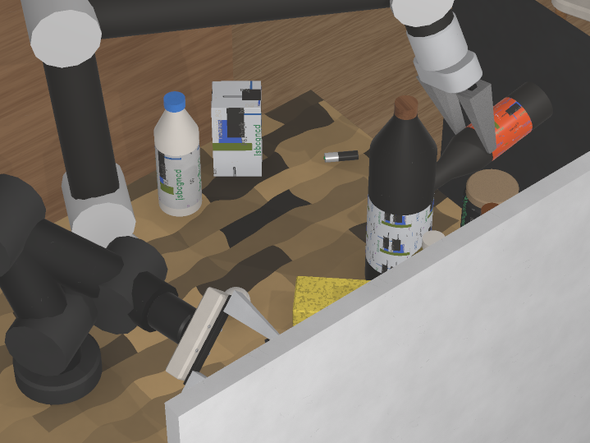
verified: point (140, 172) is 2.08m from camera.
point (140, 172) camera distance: 2.08m.
